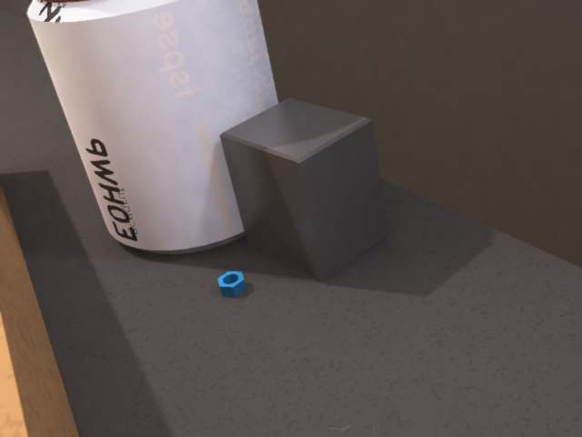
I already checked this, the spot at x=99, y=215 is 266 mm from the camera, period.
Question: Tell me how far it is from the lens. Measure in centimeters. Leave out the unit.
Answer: 26.6

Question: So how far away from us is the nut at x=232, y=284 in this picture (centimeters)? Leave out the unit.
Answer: 20.7

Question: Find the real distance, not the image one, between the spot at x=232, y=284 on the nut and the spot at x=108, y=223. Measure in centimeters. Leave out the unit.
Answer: 5.6

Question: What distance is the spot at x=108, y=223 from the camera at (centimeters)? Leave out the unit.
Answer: 23.8

